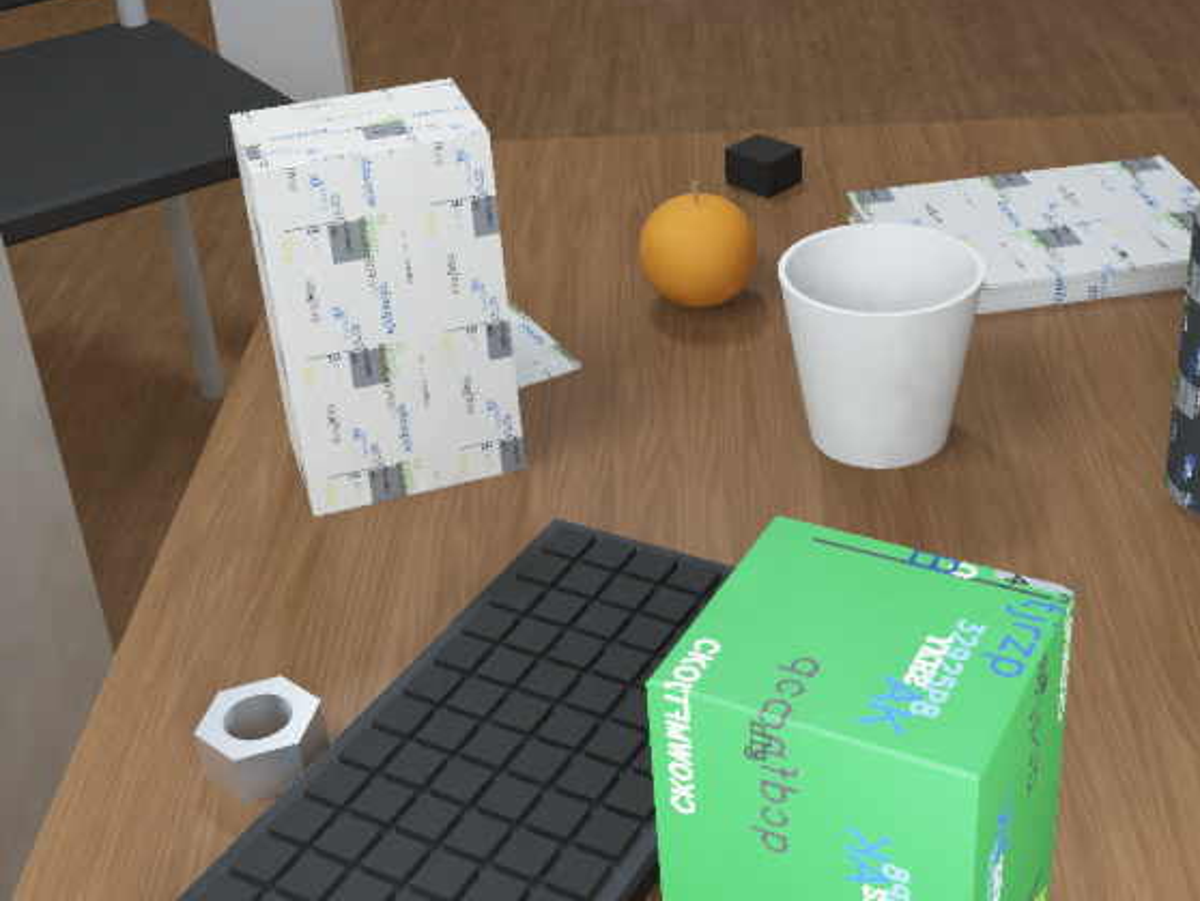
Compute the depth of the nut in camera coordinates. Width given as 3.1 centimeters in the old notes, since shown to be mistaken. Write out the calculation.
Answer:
True size ≈ 4.3 cm
Opposite edges: (201, 755), (324, 723)
Size in the image = √((324 - 201)² + (755 - 723)²) = 127 px
Focal length ≈ 1760 px
Distance = focal length × true size / size in the image = 1760 × 4.3 / 127 = 59.6 cm
